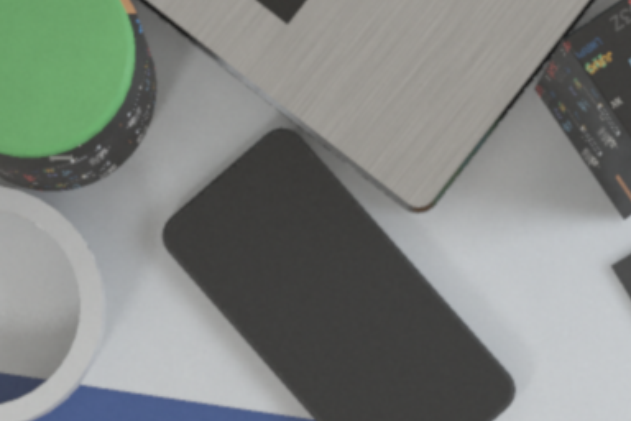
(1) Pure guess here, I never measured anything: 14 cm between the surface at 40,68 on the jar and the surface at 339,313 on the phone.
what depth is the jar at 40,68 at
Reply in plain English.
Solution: Looks like 125 cm.
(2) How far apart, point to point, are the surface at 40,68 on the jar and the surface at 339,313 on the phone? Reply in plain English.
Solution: It comes to 18 cm.
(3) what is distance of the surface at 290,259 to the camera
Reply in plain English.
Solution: 136 cm.
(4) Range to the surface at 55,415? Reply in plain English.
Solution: It's about 137 cm away.
